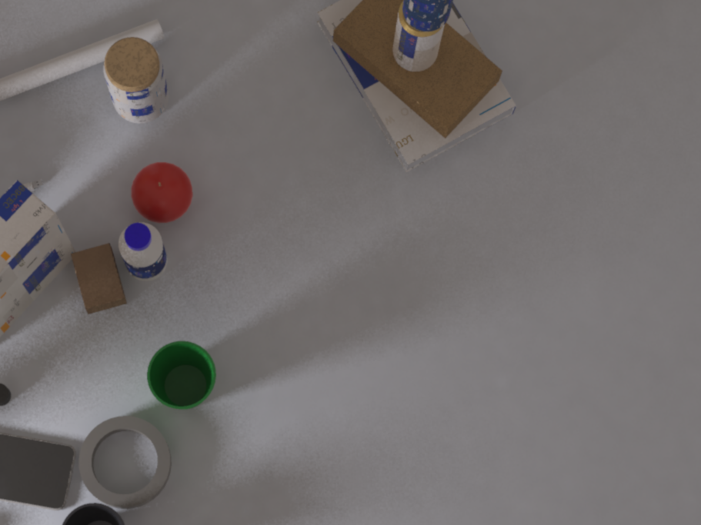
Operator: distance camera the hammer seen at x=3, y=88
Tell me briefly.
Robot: Looks like 2.29 m.
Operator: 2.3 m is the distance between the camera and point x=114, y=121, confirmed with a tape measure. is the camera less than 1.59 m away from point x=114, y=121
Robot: No
